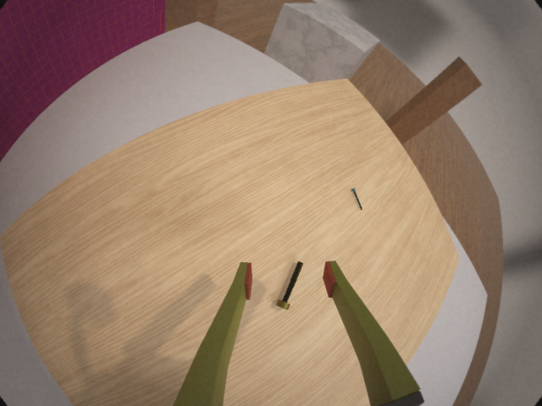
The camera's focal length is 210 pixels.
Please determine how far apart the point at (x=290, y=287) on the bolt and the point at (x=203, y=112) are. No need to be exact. about 0.2 m
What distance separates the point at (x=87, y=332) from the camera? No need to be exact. about 0.1 m
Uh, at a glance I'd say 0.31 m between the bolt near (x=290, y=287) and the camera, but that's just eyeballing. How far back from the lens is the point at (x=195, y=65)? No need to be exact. about 0.23 m
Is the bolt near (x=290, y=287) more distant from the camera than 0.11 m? yes
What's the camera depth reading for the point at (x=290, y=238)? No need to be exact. about 0.19 m
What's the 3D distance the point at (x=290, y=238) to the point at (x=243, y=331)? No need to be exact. about 0.09 m
